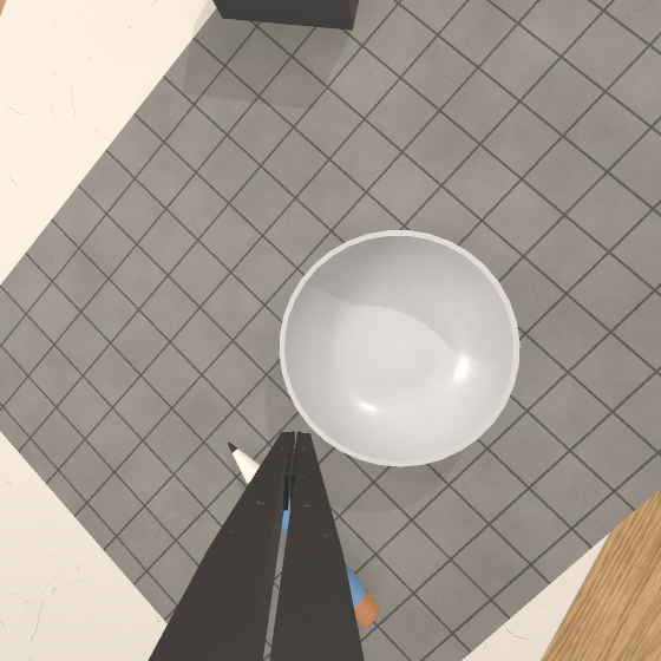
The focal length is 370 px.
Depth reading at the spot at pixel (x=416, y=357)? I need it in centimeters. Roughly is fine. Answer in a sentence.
The spot at pixel (x=416, y=357) has a depth from the camera of 23 centimetres.
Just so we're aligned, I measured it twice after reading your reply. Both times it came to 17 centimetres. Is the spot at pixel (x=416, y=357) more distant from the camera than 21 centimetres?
No.
